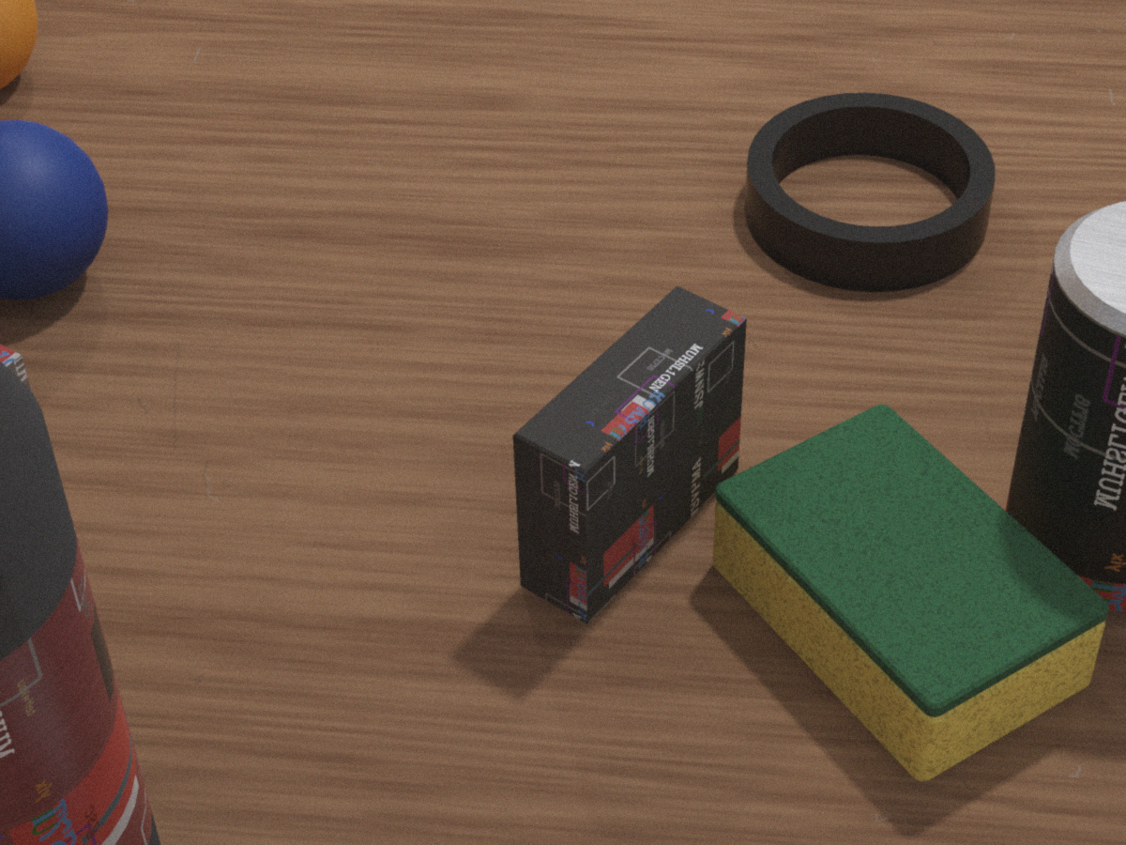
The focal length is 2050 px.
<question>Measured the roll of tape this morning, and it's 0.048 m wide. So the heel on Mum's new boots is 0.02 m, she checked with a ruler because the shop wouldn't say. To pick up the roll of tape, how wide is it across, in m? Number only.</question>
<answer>0.048</answer>
